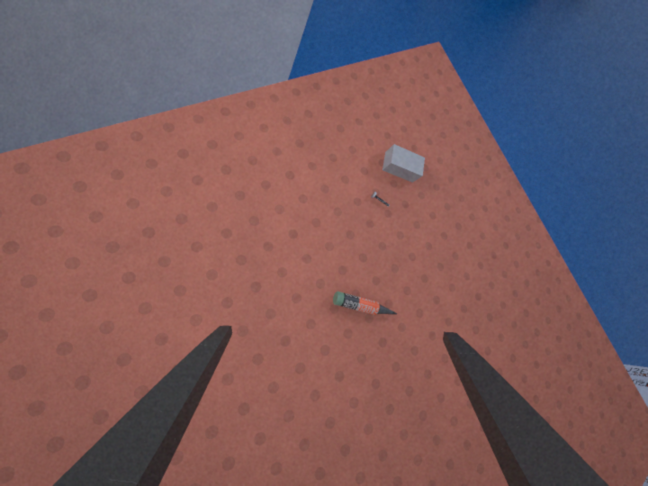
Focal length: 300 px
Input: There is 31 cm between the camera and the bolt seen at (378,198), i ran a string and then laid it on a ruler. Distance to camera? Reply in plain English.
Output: The camera sees the bolt seen at (378,198) at a depth of 31 cm.
